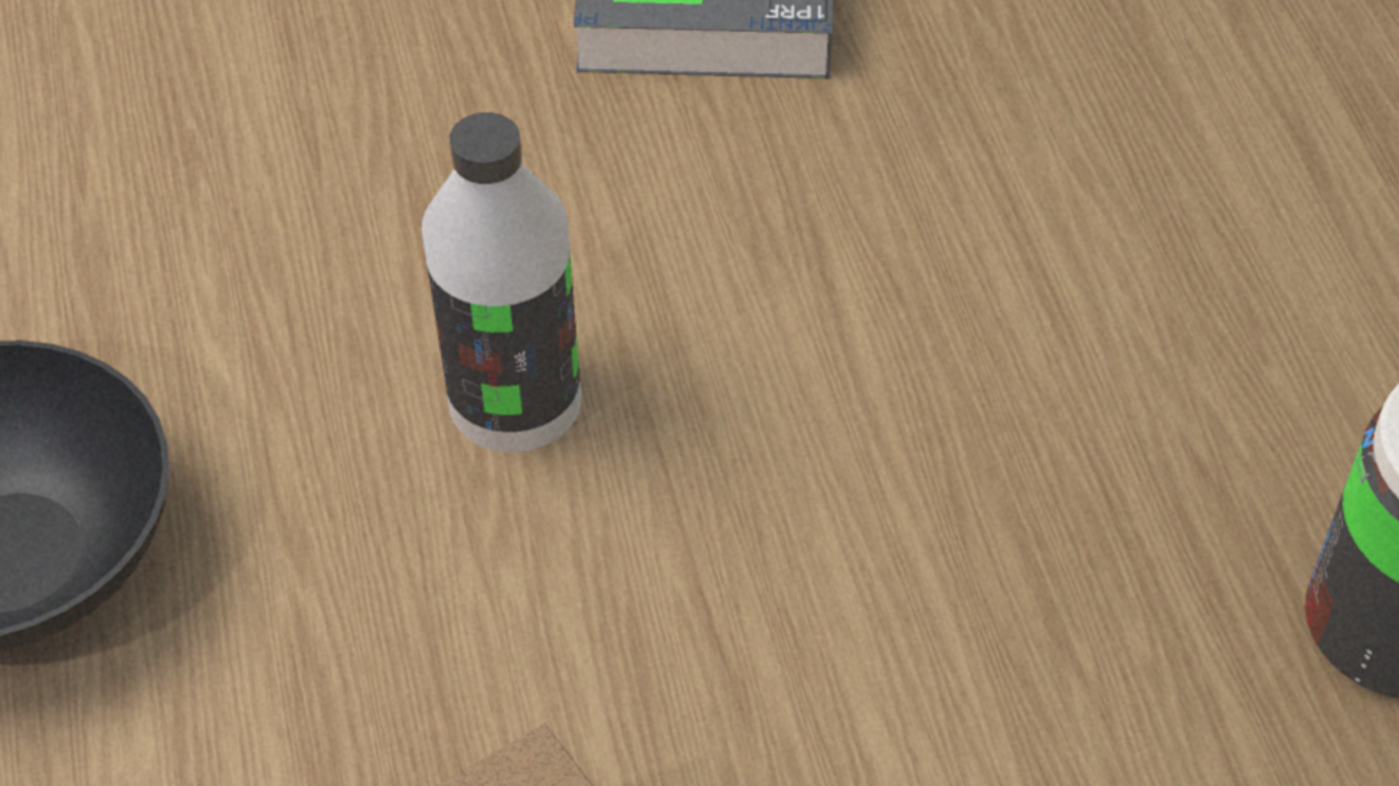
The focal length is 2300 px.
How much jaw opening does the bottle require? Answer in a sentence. The physical width of the bottle comes out to 62 millimeters.
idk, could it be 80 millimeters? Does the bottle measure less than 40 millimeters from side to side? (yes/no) no
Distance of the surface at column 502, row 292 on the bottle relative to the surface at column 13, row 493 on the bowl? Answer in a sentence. From the surface at column 13, row 493 on the bowl to the surface at column 502, row 292 on the bottle it is 261 millimeters.
